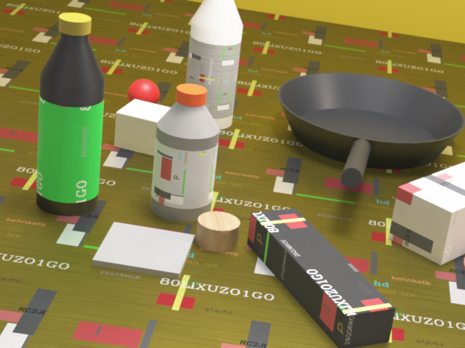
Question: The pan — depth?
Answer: Close to 147.4 cm.

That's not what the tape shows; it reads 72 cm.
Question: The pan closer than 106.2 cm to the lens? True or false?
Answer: True.

